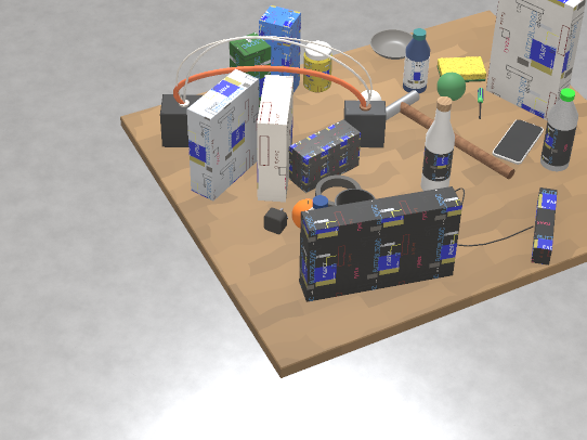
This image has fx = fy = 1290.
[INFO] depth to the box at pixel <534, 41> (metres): 2.83
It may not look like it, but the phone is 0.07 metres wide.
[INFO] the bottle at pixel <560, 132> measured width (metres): 0.06
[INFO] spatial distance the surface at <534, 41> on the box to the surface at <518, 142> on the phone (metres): 0.23
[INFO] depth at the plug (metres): 2.68
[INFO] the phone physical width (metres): 0.07
